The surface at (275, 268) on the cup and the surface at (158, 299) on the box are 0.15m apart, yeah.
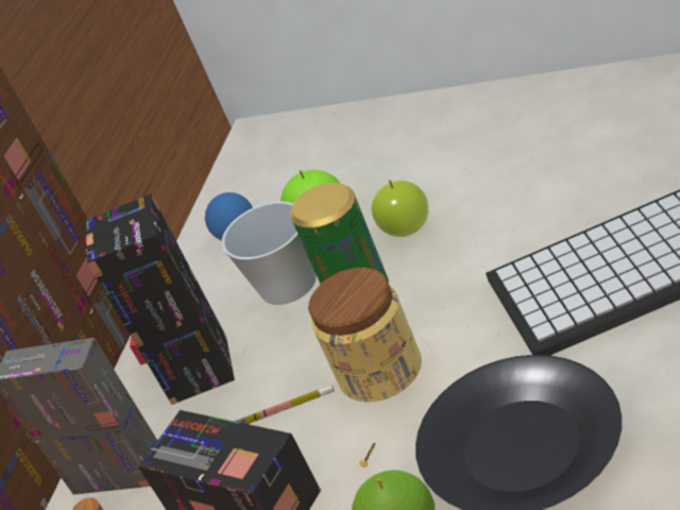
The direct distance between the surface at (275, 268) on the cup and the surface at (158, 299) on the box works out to 0.15m.
